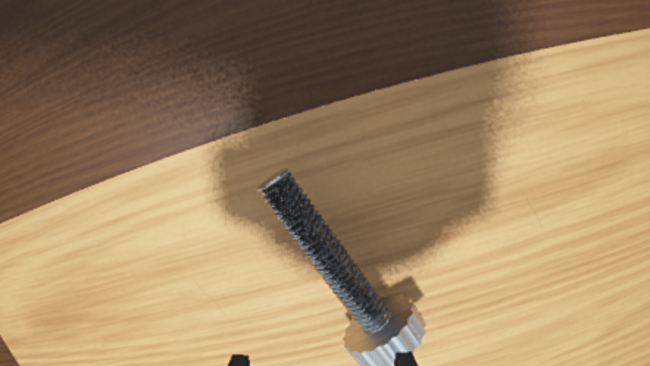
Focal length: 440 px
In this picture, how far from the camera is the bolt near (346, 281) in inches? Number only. 7.1
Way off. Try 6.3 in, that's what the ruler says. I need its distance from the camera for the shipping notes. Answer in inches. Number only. 6.3
